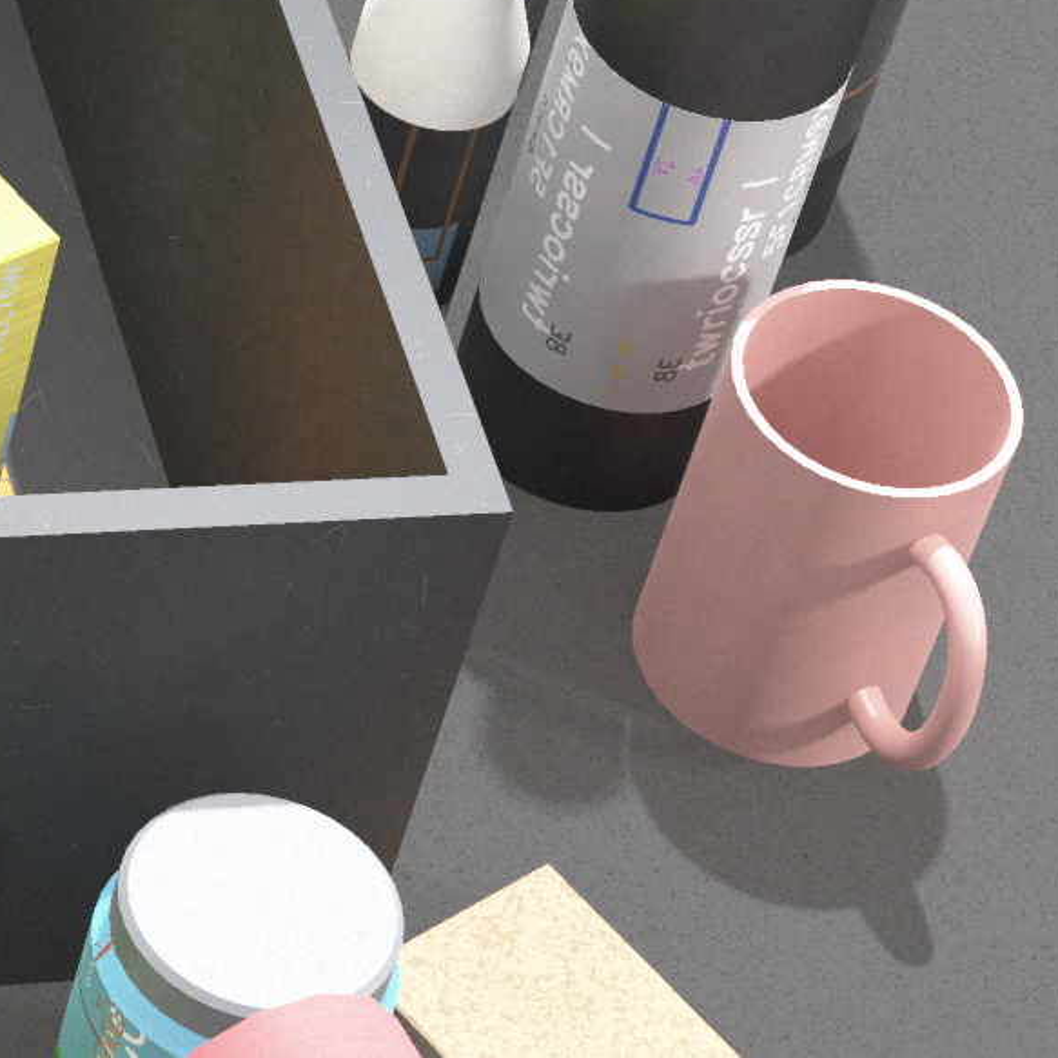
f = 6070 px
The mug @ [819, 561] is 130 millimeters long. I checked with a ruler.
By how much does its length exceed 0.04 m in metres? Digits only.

0.09

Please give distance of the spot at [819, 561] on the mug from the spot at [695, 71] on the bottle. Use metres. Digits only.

0.13

